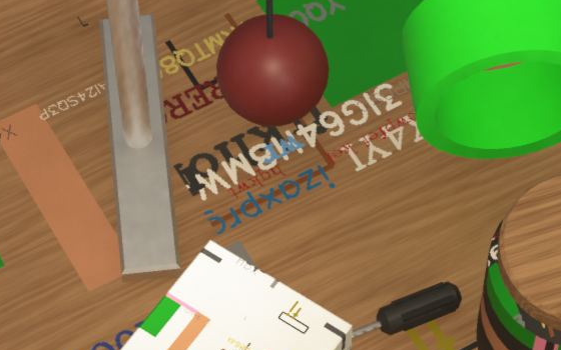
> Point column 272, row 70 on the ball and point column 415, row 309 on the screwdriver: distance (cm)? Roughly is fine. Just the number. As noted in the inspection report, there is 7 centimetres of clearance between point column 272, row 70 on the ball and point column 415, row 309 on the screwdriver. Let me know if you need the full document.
7
